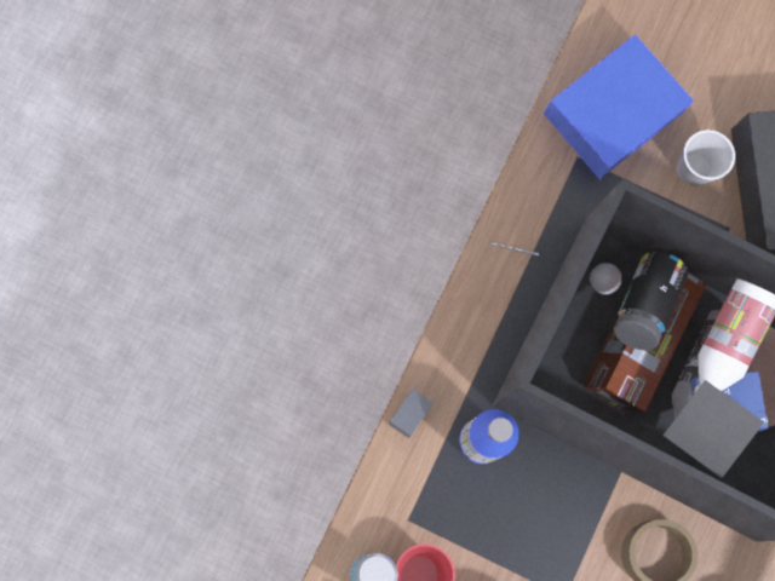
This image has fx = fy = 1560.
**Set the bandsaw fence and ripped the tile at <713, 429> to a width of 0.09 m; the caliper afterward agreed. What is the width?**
0.09 m

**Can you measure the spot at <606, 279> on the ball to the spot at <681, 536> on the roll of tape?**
approx. 0.37 m

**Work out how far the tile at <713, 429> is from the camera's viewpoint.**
approx. 2.04 m

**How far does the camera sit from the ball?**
approx. 2.19 m

